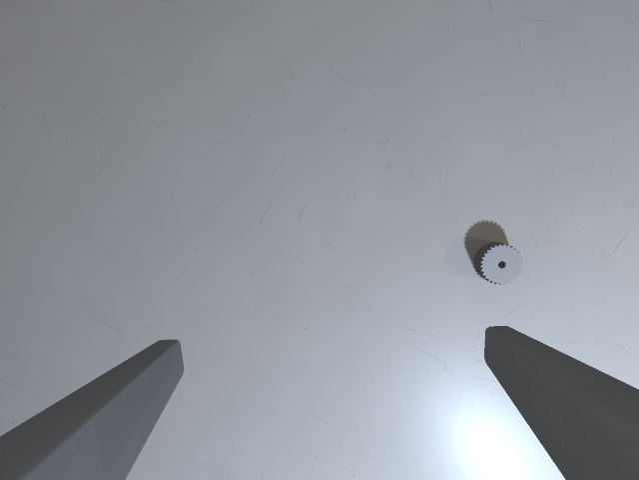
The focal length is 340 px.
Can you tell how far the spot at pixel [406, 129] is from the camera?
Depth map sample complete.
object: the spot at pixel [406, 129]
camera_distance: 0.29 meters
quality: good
0.29 meters
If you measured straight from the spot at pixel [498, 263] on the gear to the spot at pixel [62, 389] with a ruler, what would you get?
0.432 meters
